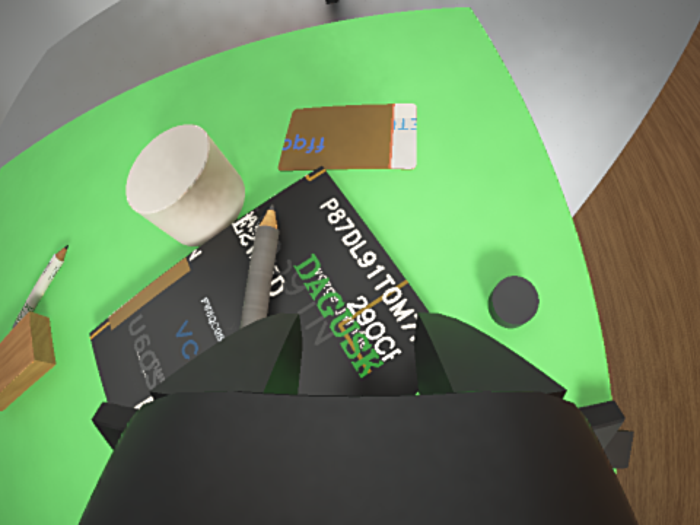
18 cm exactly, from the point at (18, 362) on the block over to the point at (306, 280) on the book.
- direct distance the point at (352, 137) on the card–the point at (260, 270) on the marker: 8 cm.
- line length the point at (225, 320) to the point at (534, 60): 136 cm.
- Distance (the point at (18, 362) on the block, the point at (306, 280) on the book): 18 cm.
